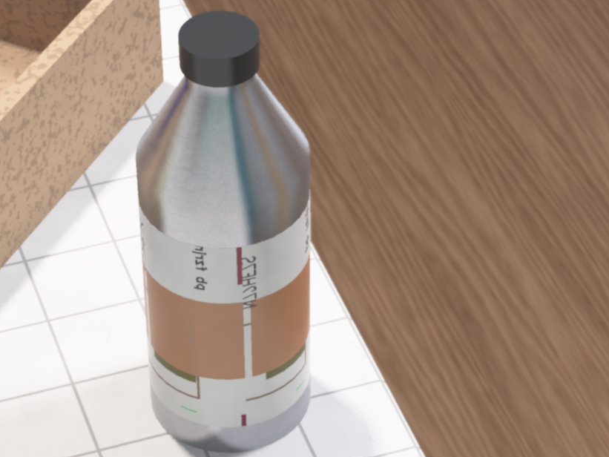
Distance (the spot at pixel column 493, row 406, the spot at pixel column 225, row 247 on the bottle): 1334mm
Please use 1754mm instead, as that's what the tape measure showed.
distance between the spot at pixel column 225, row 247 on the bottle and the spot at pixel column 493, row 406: 1754mm
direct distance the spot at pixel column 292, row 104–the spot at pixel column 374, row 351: 512mm
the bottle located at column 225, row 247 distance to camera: 1175mm
